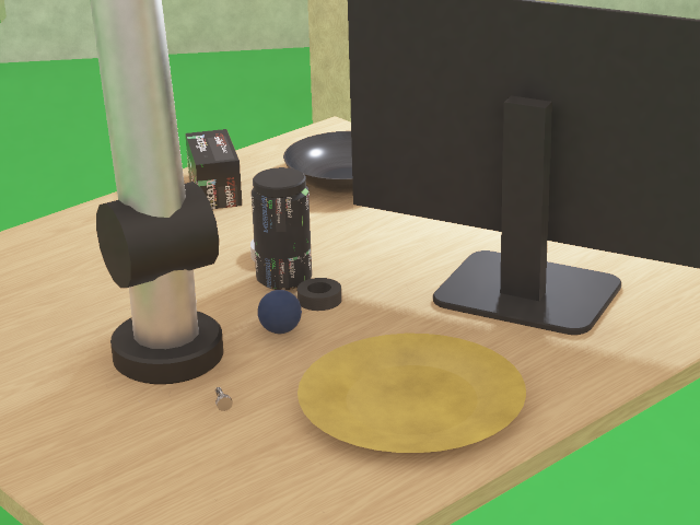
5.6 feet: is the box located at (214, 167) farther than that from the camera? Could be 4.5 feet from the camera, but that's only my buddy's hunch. yes
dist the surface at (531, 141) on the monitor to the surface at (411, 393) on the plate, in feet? 1.2
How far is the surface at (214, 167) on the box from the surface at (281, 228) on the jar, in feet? 1
